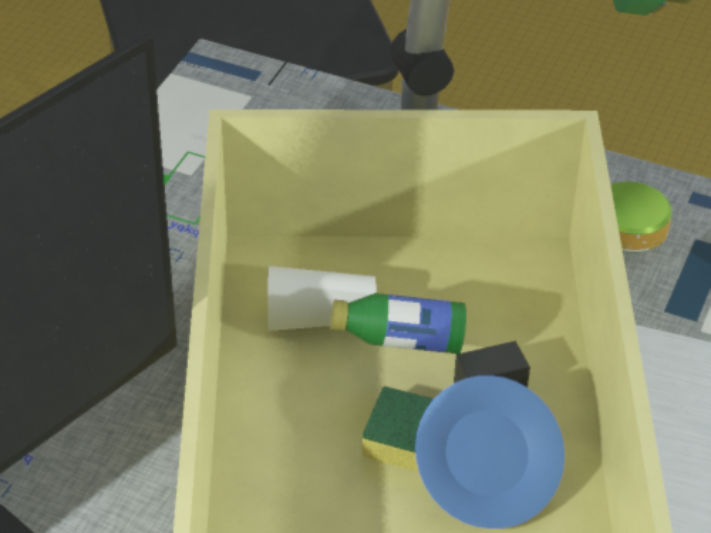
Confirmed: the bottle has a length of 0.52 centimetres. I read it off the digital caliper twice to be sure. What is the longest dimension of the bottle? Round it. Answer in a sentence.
About 13 centimetres, going by the photo. Is 0.52 centimetres a typo?
